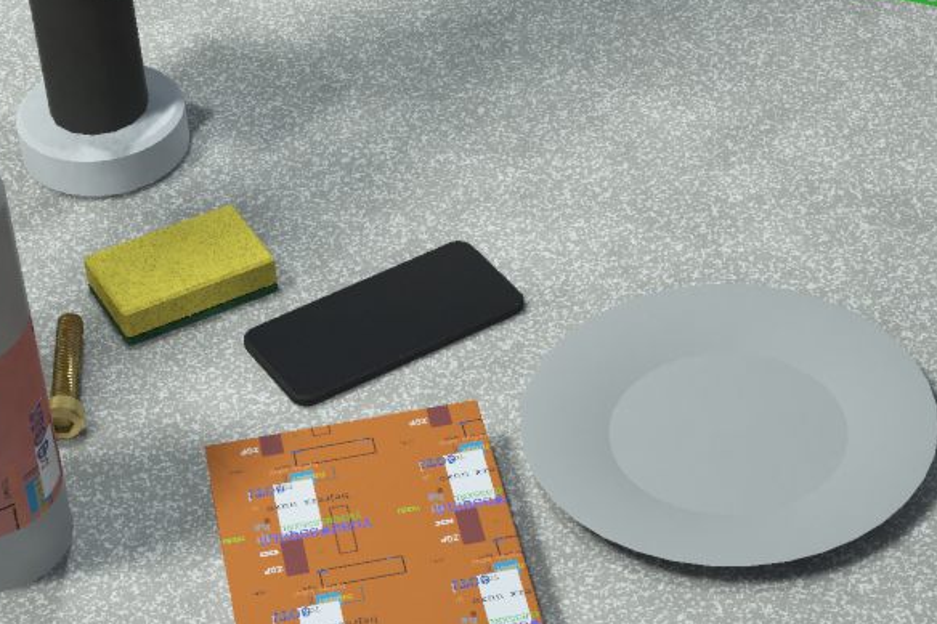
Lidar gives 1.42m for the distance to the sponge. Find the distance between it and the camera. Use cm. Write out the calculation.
Distance ≈ 142.0 cm (from the question)
No estimate is needed, so the answer is 142.0 cm.
